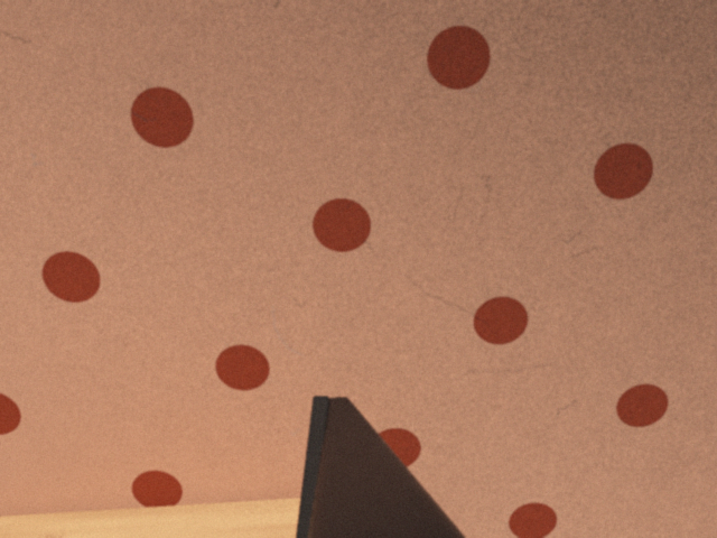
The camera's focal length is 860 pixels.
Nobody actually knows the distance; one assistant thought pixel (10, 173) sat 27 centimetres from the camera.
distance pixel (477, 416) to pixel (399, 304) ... 2.5 centimetres
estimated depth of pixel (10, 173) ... 12.3 centimetres
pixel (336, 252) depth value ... 12.7 centimetres
